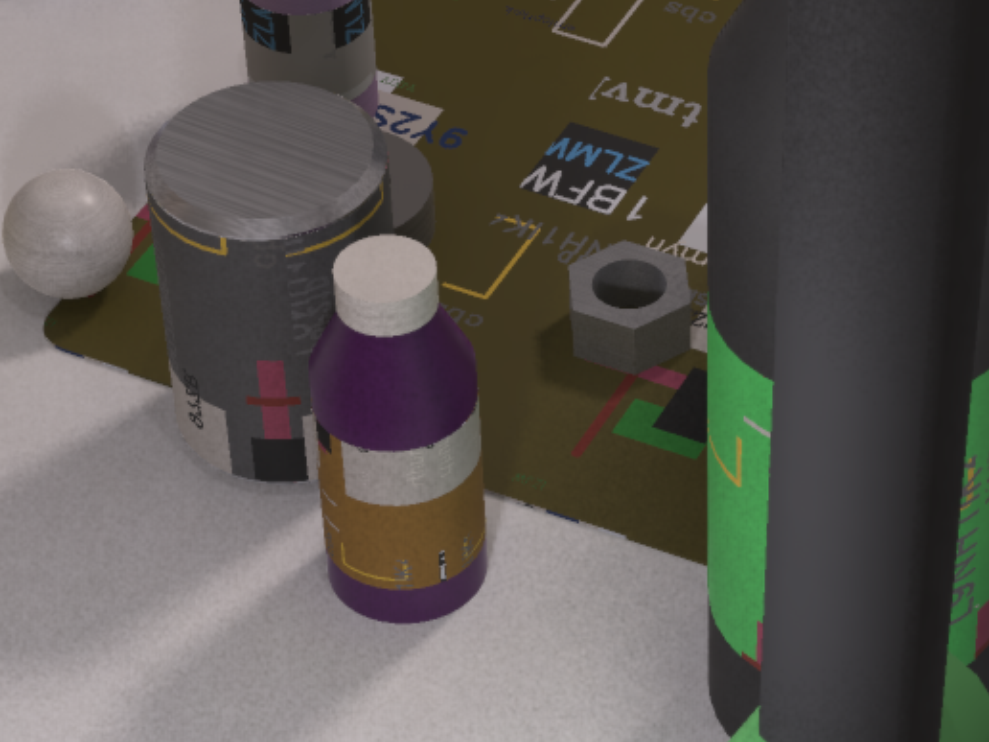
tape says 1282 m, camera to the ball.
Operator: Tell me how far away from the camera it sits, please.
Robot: Roughly 1282 mm. The 1282 m figure must have the wrong number or unit.
